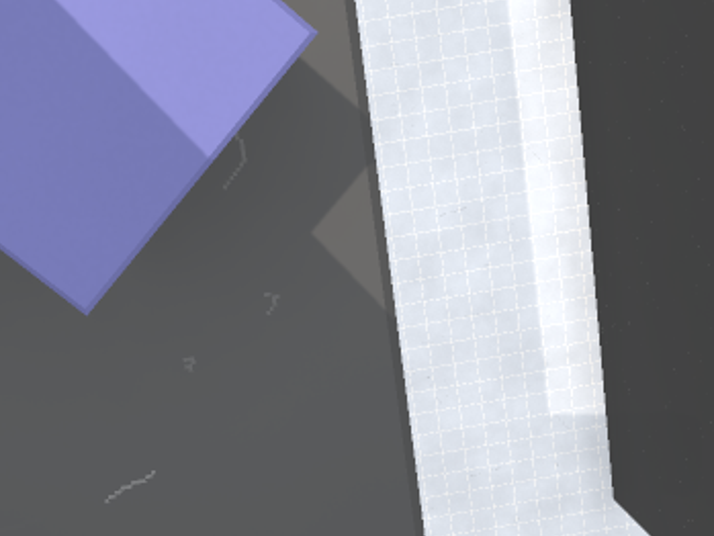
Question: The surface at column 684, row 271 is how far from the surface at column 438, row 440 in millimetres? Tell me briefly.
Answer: Around 328 mm.

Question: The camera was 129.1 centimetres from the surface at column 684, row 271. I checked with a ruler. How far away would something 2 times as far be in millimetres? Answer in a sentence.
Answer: It works out to 2582 mm.

